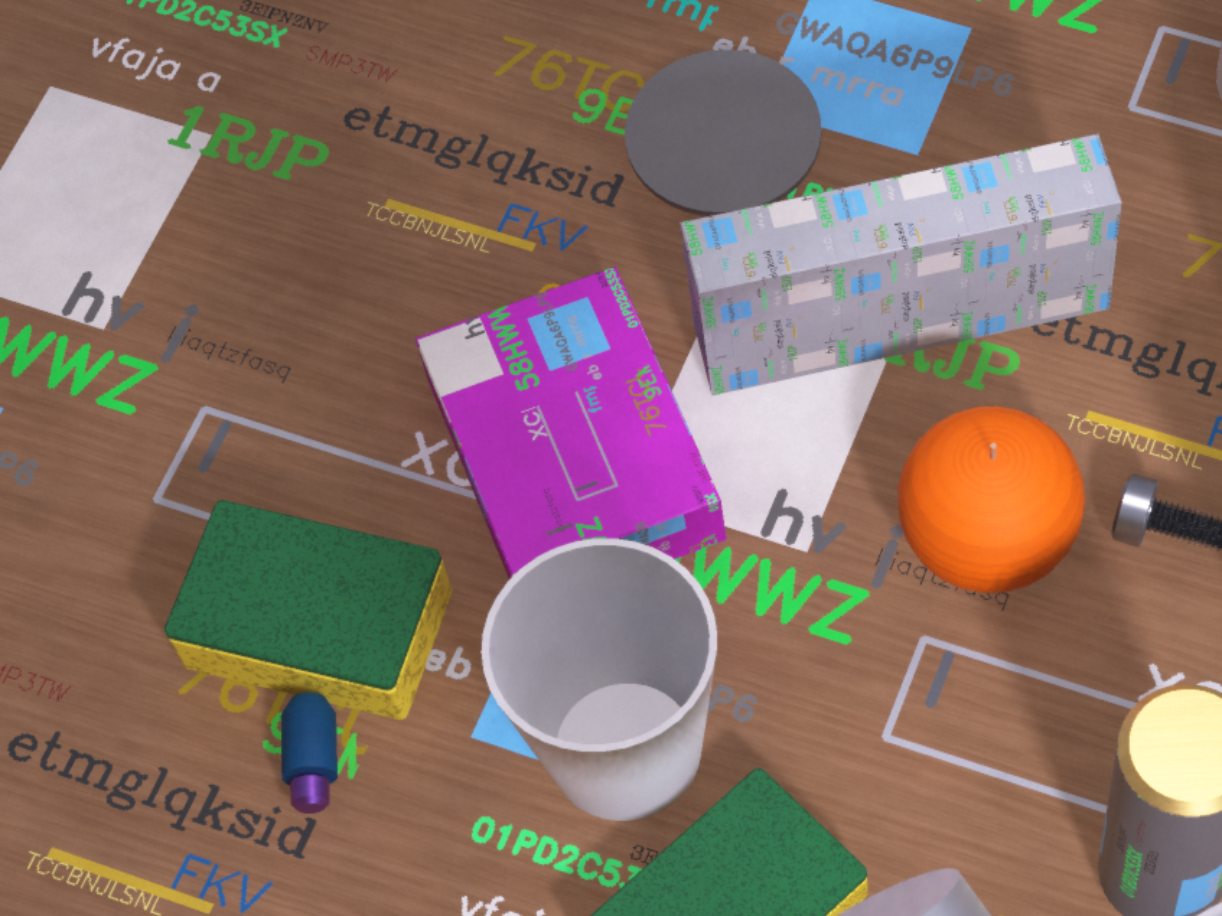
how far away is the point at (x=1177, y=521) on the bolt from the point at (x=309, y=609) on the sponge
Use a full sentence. Measured point to point, the point at (x=309, y=609) on the sponge and the point at (x=1177, y=521) on the bolt are 37 cm apart.
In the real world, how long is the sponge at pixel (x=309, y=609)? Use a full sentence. The longest visible dimension of the sponge at pixel (x=309, y=609) is 10.7 cm.
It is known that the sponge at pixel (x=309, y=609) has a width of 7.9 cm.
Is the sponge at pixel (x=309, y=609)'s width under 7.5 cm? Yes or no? No.
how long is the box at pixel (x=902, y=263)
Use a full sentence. The longest visible dimension of the box at pixel (x=902, y=263) is 20.2 cm.
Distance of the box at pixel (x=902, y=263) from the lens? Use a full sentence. The depth at the box at pixel (x=902, y=263) is 128.4 cm.
